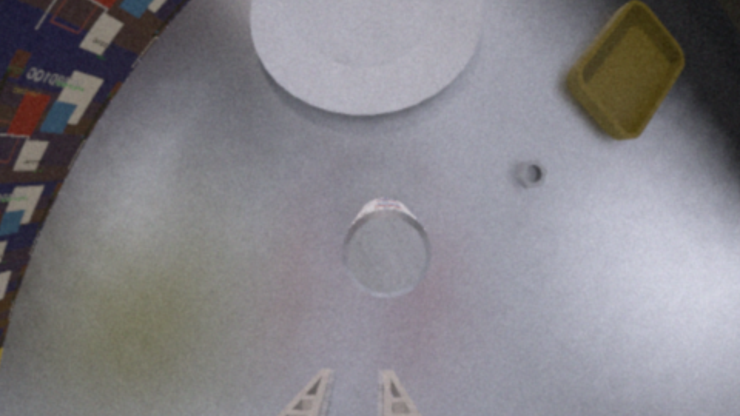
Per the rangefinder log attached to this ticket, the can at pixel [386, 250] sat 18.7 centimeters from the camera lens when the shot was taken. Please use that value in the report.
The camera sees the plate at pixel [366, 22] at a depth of 28.8 centimeters.
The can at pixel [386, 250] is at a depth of 18.7 centimeters.
